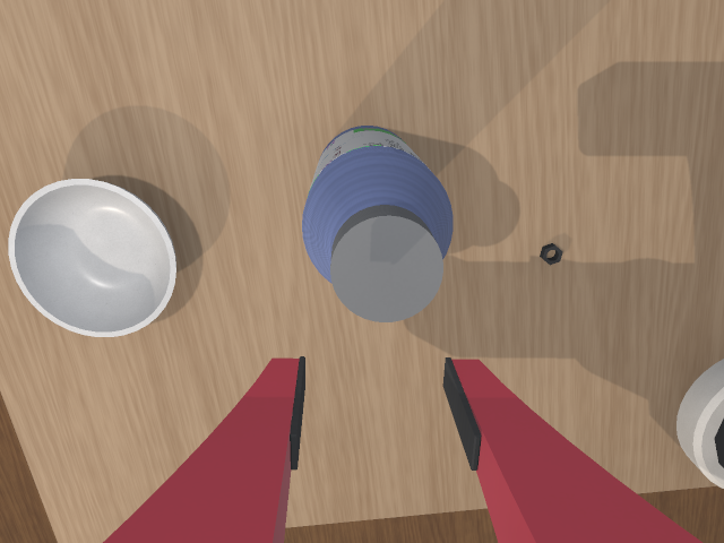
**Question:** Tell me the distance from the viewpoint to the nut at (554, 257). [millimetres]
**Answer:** 302 millimetres.

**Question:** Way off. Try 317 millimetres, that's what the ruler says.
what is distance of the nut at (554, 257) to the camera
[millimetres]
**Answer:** 317 millimetres.

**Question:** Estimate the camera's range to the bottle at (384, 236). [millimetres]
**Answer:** 152 millimetres.

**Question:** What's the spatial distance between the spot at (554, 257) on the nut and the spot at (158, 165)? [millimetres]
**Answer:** 224 millimetres.

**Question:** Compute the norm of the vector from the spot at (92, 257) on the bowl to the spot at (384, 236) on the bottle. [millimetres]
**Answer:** 221 millimetres.

